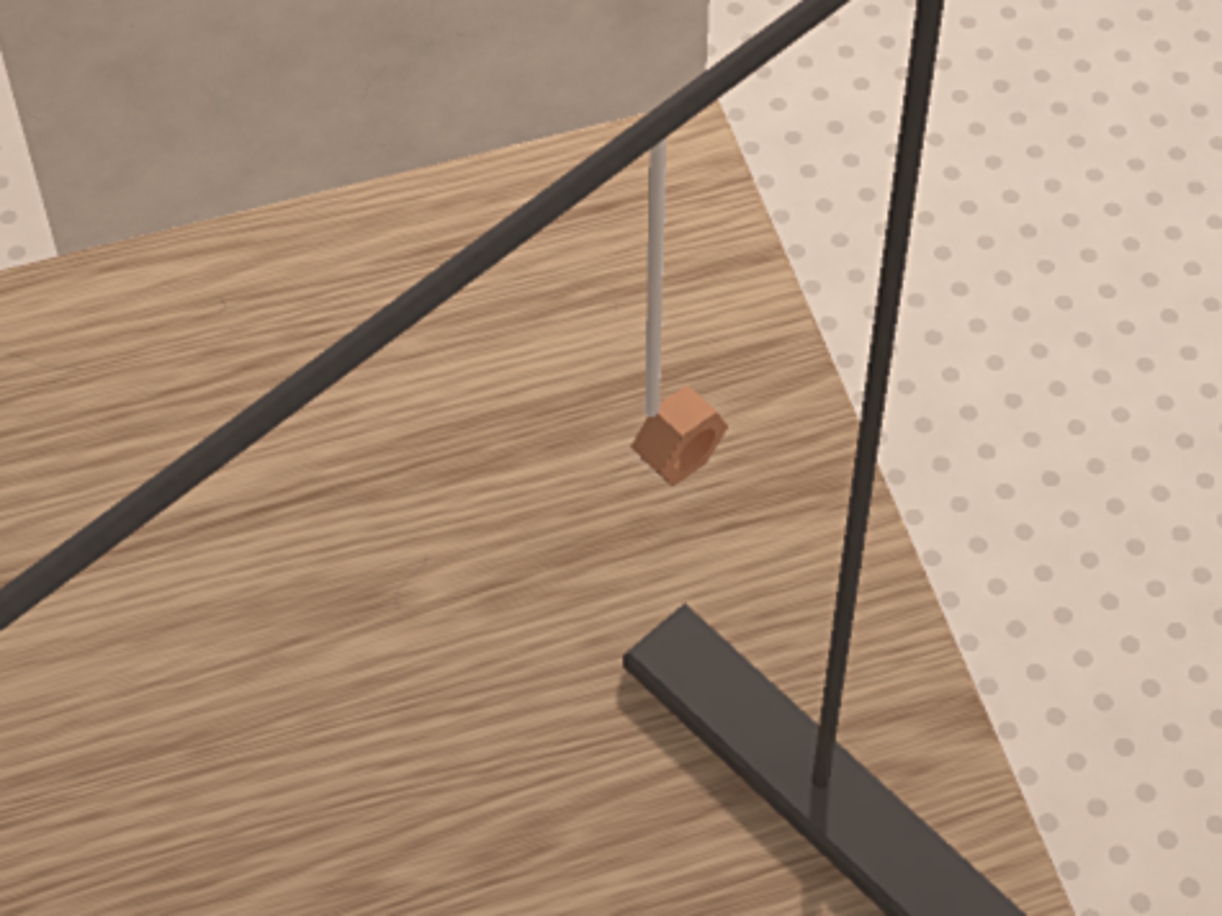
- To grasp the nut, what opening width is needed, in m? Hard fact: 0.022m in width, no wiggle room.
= 0.022
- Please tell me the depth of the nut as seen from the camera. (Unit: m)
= 0.722
